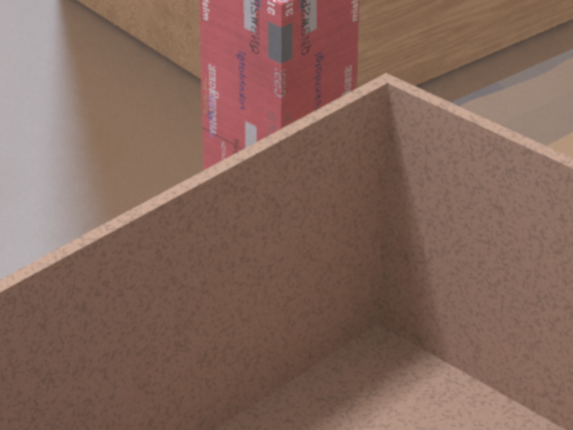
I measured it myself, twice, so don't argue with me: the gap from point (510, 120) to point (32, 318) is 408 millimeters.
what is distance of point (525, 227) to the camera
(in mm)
roughly 771 millimeters
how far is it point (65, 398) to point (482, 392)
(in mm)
roughly 201 millimeters
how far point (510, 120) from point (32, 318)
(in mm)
408 millimeters
